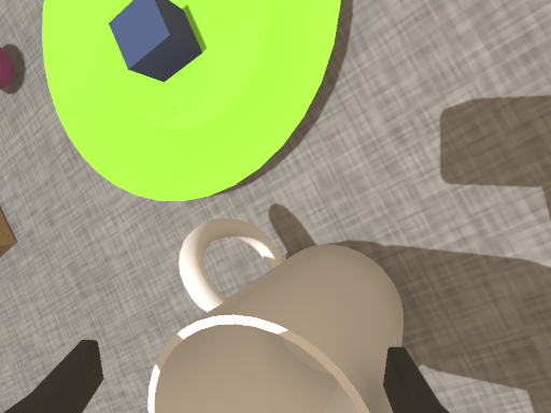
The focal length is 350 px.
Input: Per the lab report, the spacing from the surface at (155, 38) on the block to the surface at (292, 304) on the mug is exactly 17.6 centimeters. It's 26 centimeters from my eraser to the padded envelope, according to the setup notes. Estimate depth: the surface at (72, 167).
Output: Approximately 29.4 centimeters
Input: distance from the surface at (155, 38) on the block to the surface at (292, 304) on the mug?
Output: 17.6 centimeters
